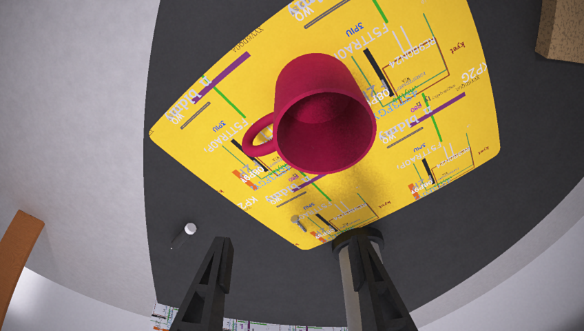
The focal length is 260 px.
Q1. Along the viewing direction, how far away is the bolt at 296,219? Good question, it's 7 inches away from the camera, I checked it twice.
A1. 7 inches

